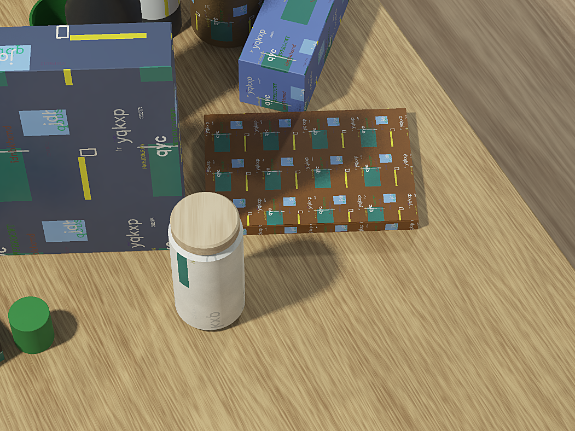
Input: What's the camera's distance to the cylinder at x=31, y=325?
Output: 1.54 metres
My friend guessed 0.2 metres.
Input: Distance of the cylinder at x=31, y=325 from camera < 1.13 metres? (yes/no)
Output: no
